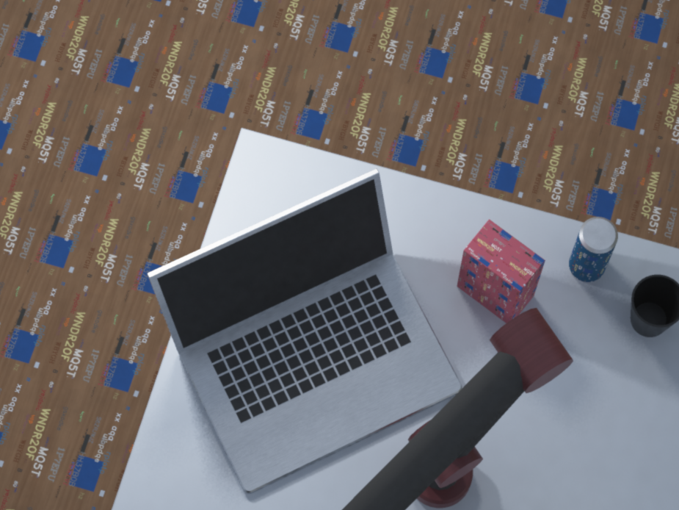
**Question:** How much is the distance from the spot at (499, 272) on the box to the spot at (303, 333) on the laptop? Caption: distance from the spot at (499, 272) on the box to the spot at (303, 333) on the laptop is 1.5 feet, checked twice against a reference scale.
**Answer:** 1.5 feet

